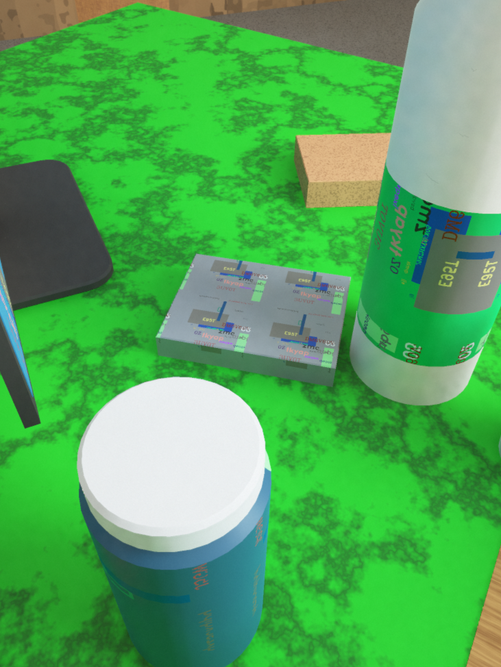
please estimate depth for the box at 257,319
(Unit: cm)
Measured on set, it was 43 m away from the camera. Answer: It looks closer to 43 centimeters, so I'd double-check that 43 m.
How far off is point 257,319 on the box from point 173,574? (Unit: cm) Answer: 25 centimeters
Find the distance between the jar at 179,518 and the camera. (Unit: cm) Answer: 18 centimeters
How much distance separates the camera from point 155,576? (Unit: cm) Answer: 20 centimeters
